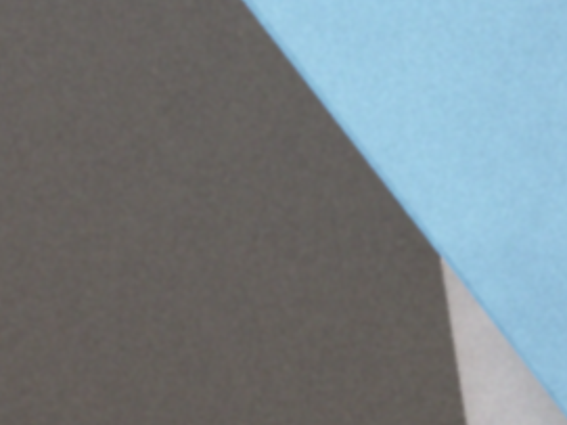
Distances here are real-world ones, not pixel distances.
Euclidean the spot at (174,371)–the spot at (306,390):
159 mm
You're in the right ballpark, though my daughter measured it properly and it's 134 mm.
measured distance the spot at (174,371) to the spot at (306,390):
134 mm
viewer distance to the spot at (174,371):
873 mm
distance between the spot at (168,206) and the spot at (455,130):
630 mm
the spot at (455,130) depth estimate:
156 mm
